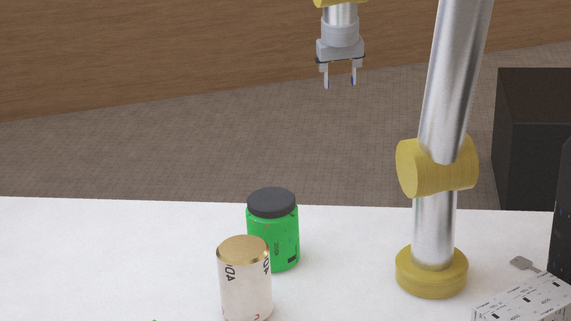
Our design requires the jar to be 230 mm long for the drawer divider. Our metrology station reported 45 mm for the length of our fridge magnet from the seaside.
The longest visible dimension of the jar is 130 mm.
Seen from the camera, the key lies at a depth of 1226 mm.
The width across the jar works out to 78 mm.
